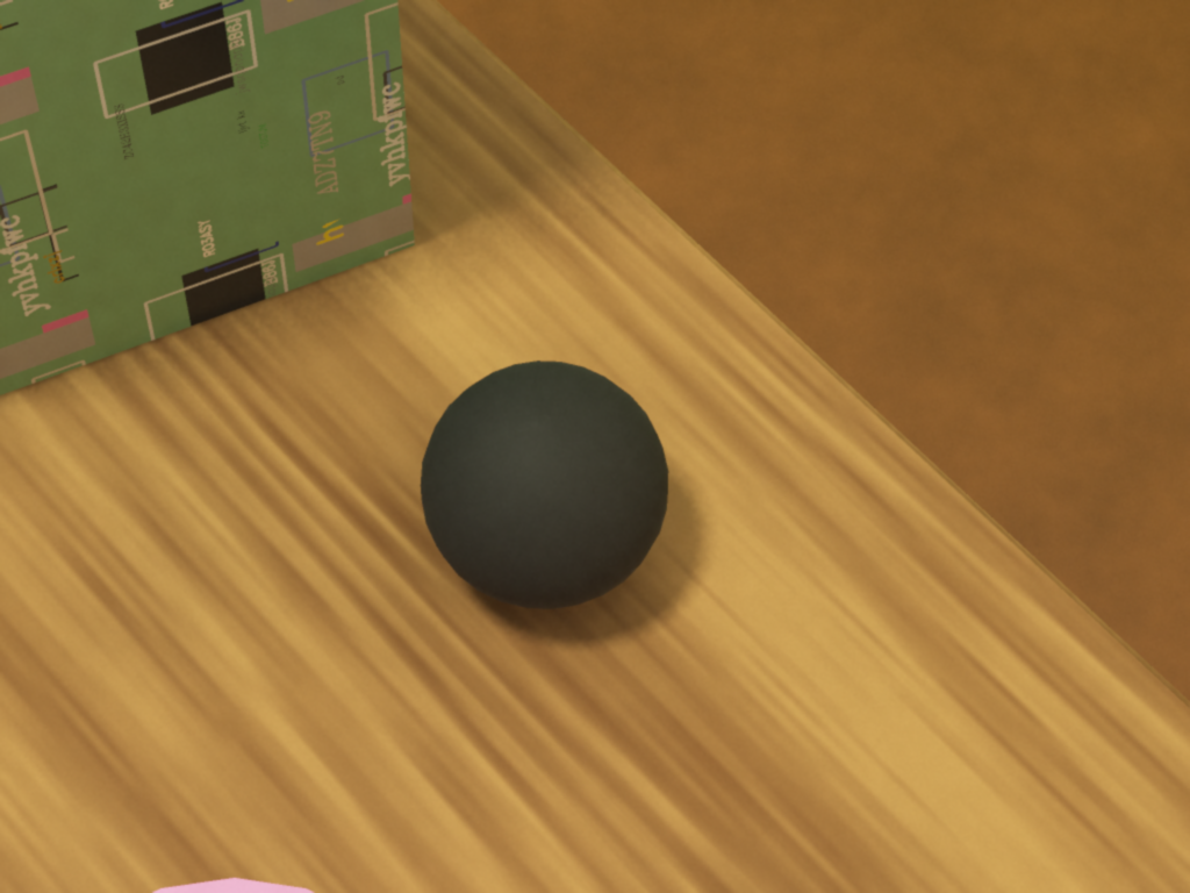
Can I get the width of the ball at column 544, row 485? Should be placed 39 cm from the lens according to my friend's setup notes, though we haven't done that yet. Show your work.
Depth ~ 52.1 cm
Endpoints: (421, 484), (667, 484)
Size in the image = 667 - 421 = 246 px
Focal length ~ 2990 px
True size = depth * size in the image / focal length = 52.1 * 246 / 2990 = 4.3 cm
